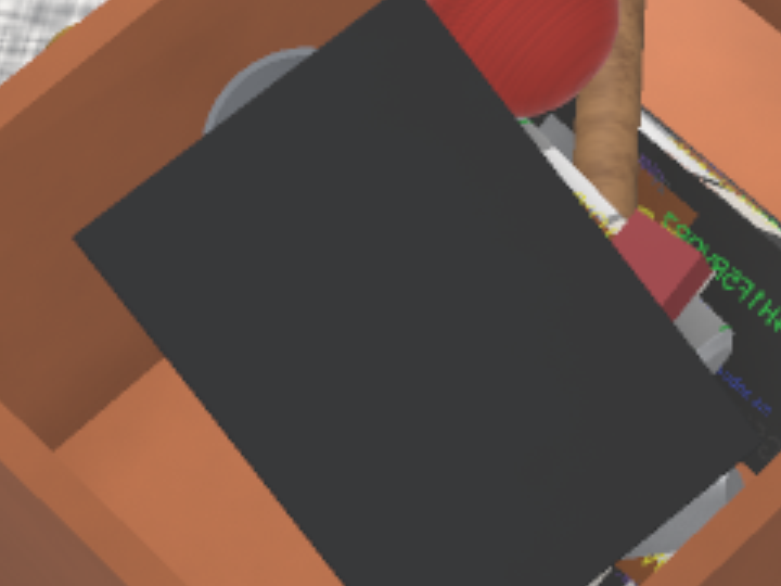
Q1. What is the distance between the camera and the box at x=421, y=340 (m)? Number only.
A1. 1.086

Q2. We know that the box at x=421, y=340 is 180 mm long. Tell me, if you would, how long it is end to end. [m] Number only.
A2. 0.18

